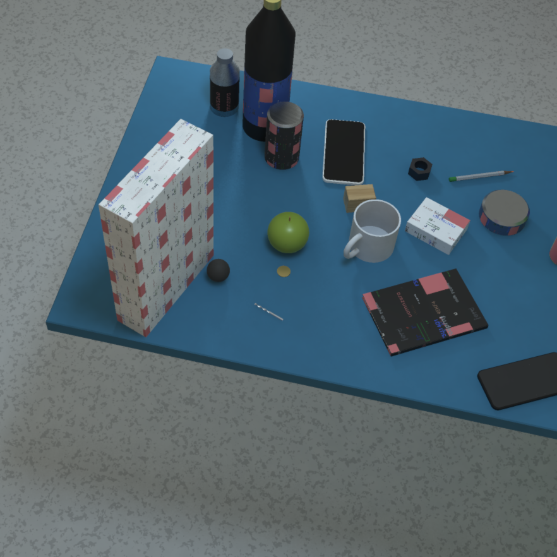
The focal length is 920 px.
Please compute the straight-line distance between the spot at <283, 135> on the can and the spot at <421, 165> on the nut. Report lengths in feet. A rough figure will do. 1
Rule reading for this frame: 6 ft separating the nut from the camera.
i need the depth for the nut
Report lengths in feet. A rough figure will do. 6
